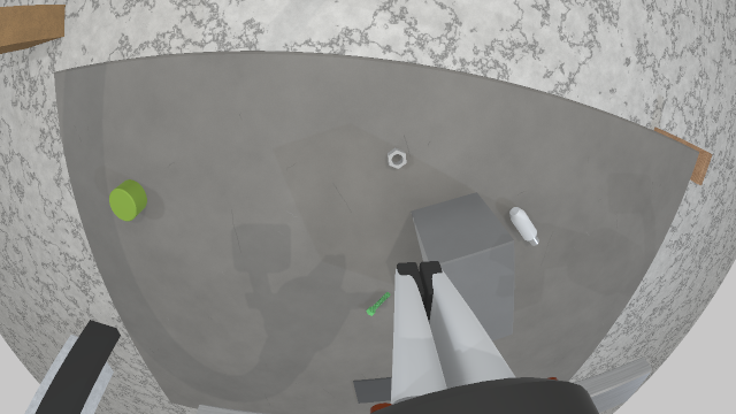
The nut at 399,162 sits 9.3 inches from the camera.
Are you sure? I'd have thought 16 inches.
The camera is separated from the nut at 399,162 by 9.3 inches.
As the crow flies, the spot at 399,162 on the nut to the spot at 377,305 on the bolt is 5.7 inches.
